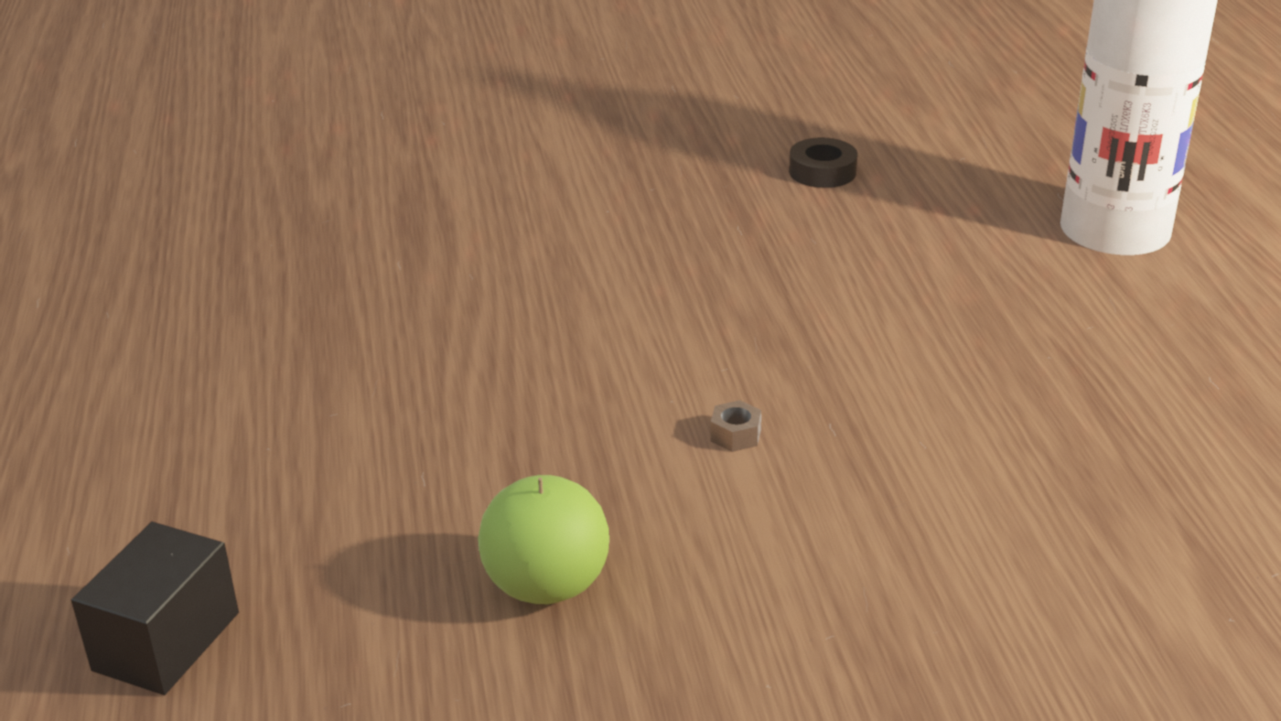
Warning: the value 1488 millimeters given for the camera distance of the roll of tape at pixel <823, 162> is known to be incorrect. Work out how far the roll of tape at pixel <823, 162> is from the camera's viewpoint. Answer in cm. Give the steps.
Physical size ≈ 5.7 cm
Endpoints: (790, 160), (856, 165)
Apparent size = √((856 - 790)² + (165 - 160)²) = 66 px
Focal length ≈ 1630 px
Distance from the camera = focal length · physical size / apparent size = 1630 · 5.7 / 66 = 140.8 cm
